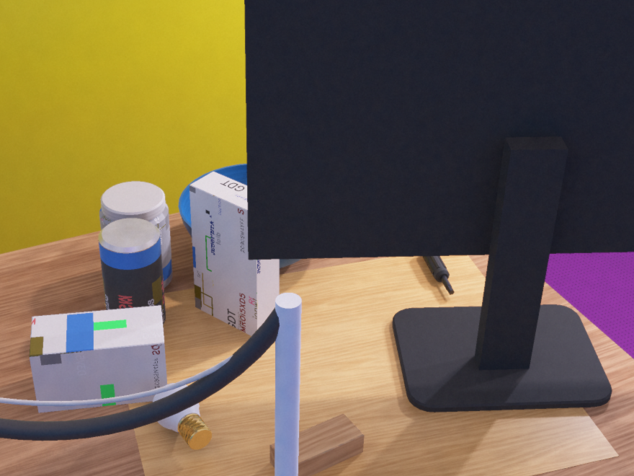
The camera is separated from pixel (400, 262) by 1.311 m.
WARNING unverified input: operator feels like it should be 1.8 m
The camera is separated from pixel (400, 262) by 1.311 m.
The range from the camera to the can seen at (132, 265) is 1.115 m.
